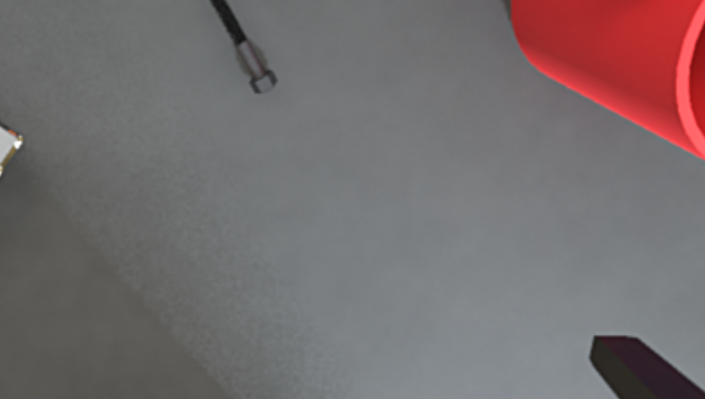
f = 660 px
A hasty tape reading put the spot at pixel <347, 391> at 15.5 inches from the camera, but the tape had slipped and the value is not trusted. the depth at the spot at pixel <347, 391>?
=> 13.8 inches
